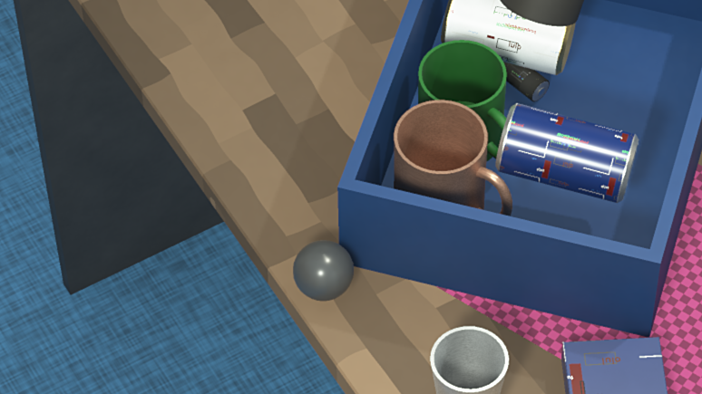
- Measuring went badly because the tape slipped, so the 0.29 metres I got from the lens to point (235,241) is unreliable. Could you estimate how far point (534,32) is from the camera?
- about 2.49 metres
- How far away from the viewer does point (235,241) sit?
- about 3.33 metres
